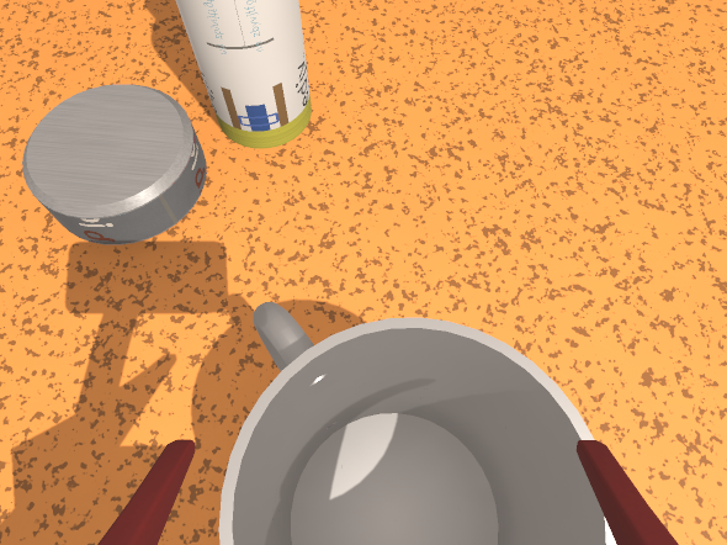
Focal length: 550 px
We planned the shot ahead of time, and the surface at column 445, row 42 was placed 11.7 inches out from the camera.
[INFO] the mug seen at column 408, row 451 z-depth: 7.9 inches
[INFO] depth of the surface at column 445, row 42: 11.7 inches
